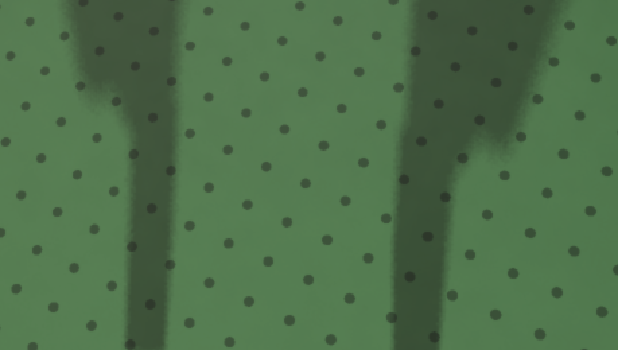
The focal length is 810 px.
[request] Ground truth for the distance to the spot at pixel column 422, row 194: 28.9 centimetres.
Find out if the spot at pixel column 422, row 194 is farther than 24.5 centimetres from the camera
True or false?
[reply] true
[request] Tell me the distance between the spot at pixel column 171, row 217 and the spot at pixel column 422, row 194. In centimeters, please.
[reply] 8.9 centimetres
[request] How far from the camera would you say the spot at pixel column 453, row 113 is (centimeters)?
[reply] 29.7 centimetres
